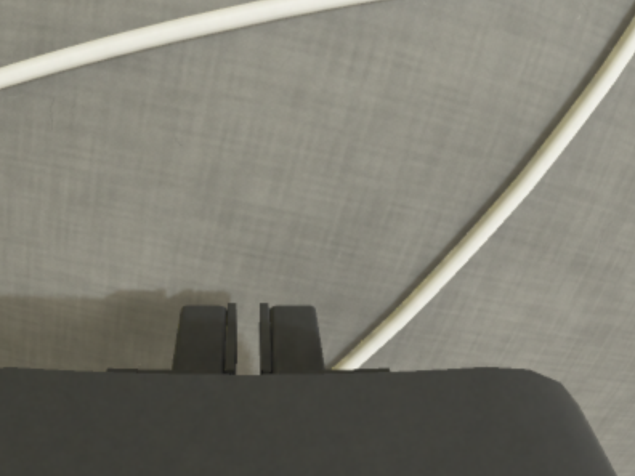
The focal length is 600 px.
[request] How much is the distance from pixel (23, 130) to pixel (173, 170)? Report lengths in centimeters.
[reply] 4
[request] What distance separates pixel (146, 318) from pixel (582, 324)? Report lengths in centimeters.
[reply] 14
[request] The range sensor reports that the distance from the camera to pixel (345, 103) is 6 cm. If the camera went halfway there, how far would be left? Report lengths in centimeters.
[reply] 3
